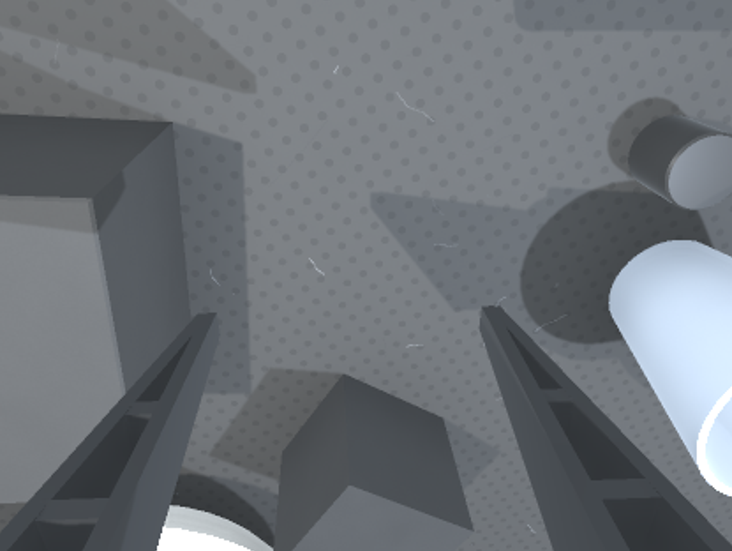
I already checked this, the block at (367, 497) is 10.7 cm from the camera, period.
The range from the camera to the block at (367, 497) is 10.7 cm.
